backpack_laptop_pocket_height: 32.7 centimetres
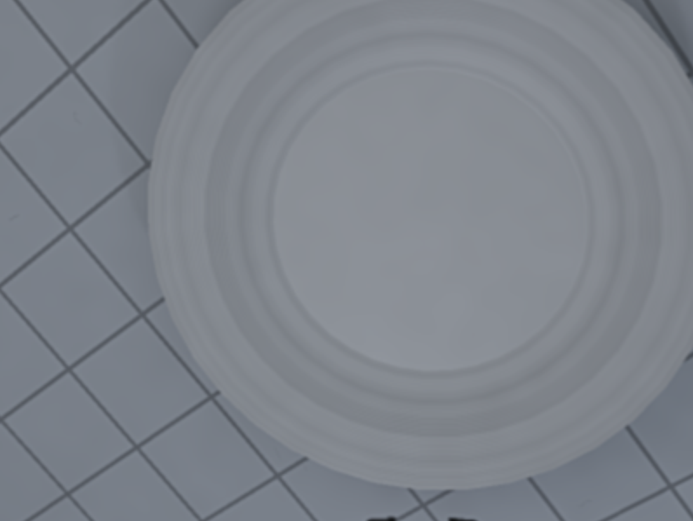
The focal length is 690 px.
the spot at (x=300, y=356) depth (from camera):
33.6 centimetres.
